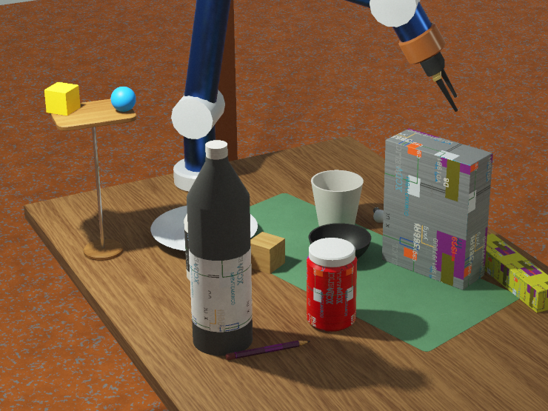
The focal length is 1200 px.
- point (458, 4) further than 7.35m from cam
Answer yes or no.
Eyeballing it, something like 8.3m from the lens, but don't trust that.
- no
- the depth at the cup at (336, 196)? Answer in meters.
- 2.04m
